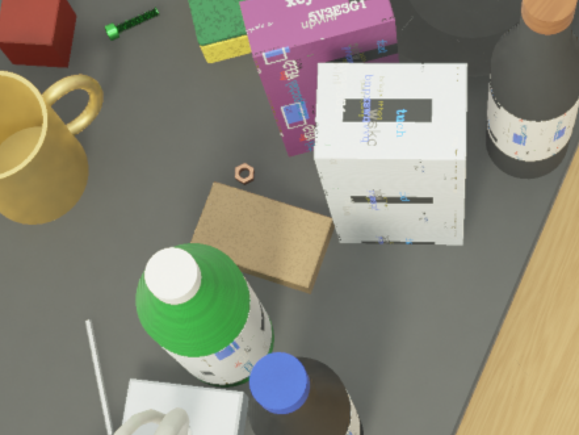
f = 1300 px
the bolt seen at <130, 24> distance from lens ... 100 centimetres.
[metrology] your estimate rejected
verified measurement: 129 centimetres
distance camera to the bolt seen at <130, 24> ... 129 centimetres.
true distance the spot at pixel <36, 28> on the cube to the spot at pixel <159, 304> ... 38 centimetres.
